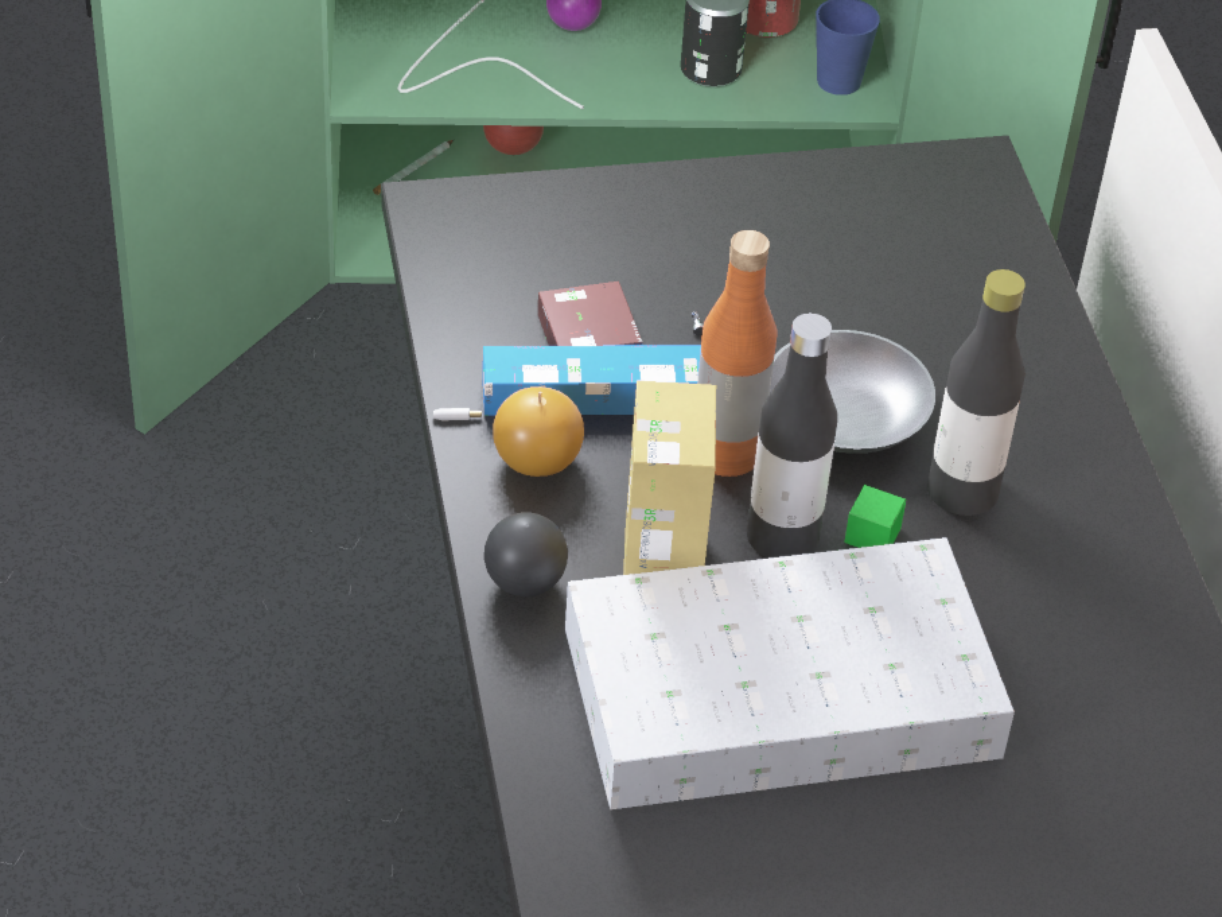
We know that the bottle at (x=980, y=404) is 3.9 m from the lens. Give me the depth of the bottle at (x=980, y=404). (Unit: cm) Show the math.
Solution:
Distance from the camera = 390.0 cm (from the question)
Answer: 390.0 cm
